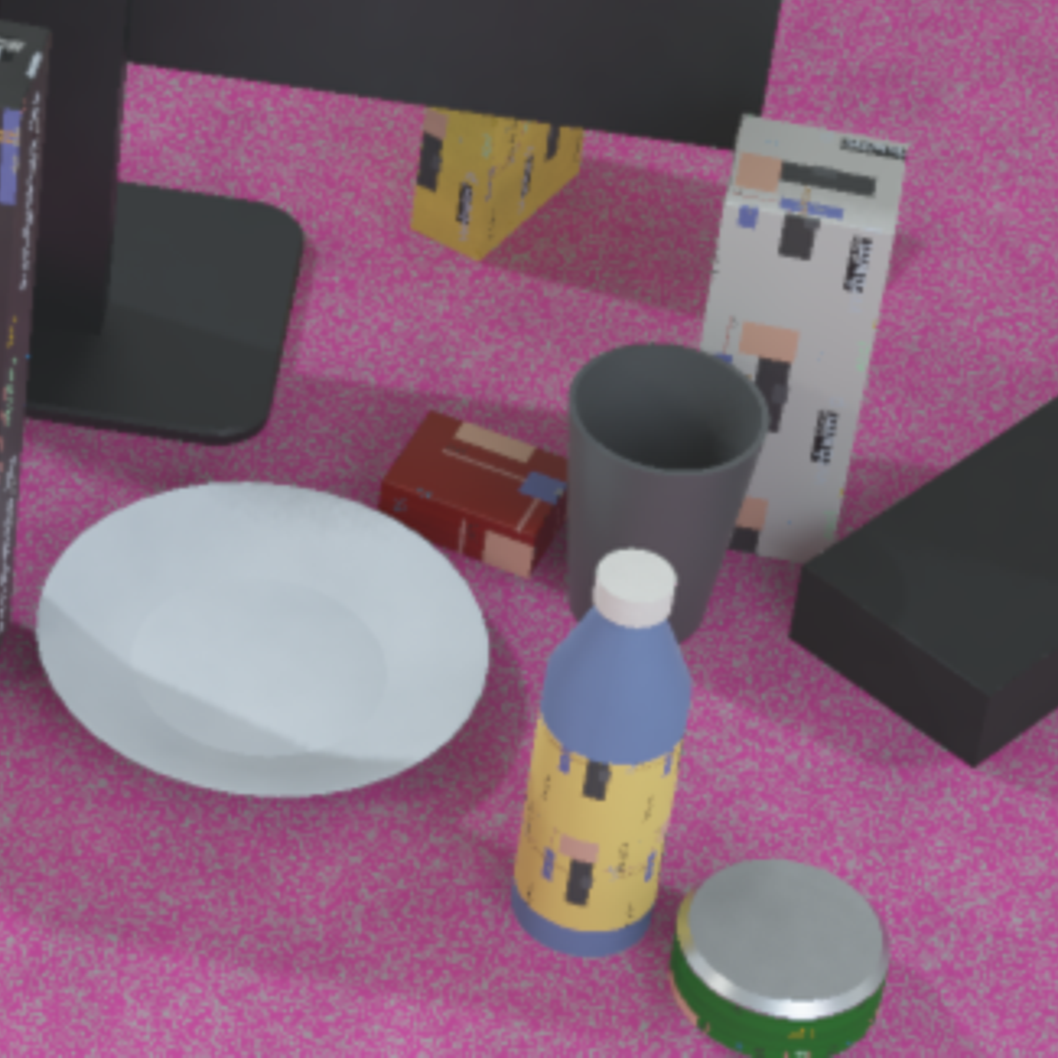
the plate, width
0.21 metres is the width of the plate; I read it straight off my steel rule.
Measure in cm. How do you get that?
Physical span ≈ 21.0 cm (from the question)
Answer: 21.0 cm
